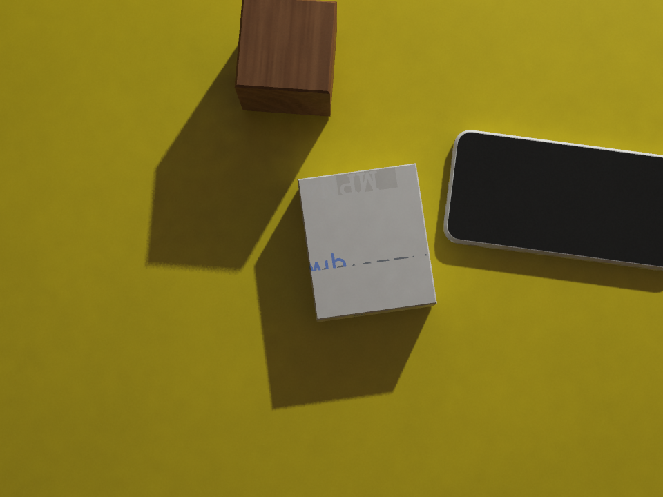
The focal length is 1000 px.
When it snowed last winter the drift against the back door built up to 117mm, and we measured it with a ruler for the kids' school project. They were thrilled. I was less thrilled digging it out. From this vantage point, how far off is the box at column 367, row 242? 586mm
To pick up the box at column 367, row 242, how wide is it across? 71mm
